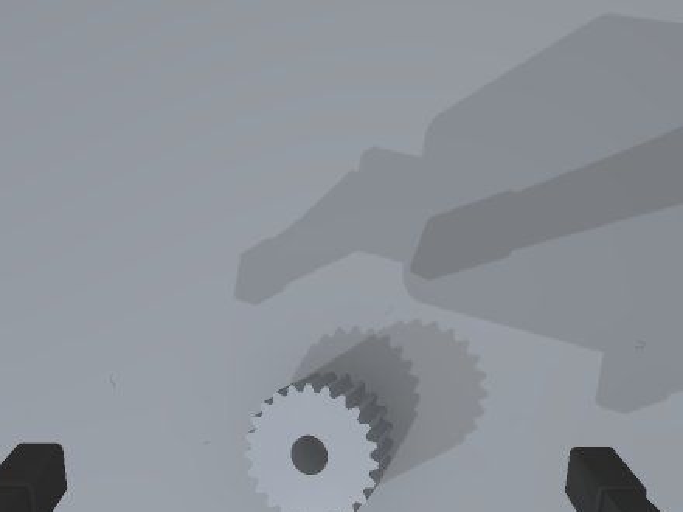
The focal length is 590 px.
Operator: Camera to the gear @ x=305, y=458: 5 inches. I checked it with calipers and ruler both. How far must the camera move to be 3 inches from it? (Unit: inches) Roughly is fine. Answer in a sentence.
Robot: That would be 2 inches.
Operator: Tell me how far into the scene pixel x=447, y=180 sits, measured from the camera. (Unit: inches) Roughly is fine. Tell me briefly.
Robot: Depth: 5 inches.
